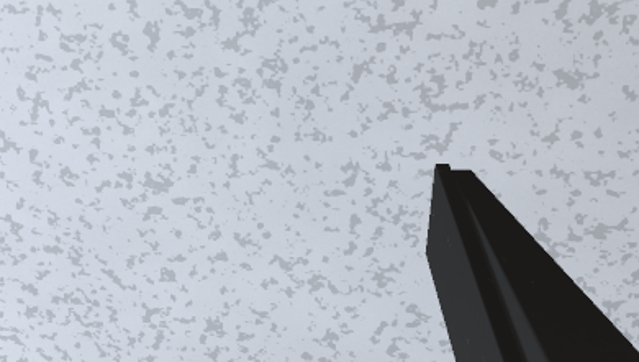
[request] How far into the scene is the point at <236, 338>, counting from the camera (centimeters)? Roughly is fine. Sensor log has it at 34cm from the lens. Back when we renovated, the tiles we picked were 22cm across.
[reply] 34cm.
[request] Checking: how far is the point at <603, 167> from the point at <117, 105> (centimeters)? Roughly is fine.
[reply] 14cm.
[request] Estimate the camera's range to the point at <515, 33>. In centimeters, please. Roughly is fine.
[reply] 27cm.
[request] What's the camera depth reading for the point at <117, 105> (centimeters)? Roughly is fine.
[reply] 30cm.
